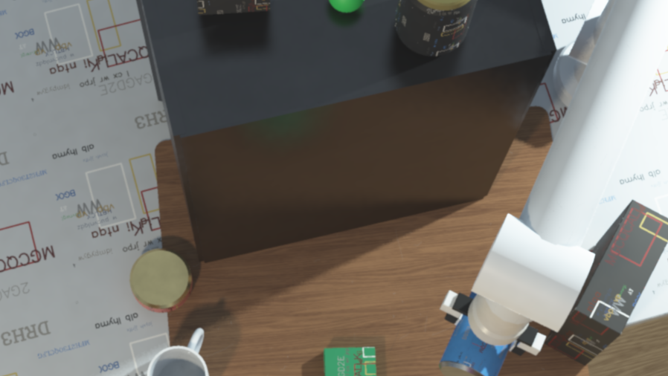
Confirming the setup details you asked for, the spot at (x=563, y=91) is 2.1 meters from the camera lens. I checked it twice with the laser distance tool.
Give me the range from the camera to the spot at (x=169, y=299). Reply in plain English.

The depth is 1.99 meters.

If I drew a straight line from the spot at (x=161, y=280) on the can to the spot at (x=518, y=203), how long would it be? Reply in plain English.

Straight line: 0.49 meters.

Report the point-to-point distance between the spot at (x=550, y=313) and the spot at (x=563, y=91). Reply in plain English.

0.68 meters

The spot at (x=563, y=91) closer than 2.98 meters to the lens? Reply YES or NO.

YES

